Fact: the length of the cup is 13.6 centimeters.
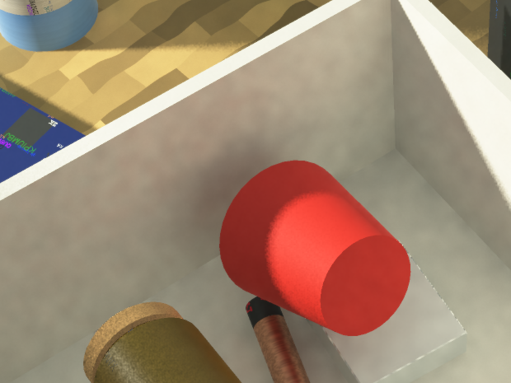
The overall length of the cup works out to 13.6 centimeters.
